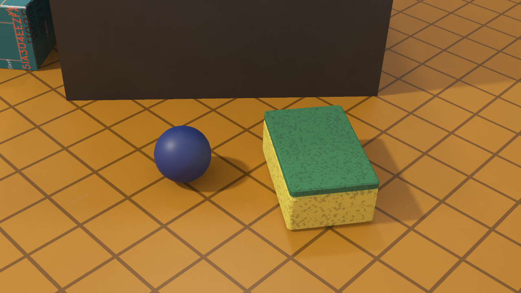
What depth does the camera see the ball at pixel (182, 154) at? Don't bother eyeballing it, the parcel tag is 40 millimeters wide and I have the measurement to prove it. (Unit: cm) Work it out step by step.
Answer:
Real size ≈ 3.8 cm
Edge pixels: (154, 154), (211, 154)
Size in pixels = 211 - 154 = 57 px
Focal length ≈ 660 px
Distance from the camera = focal length * real size / size in pixels = 660 * 3.8 / 57 = 44.0 cm
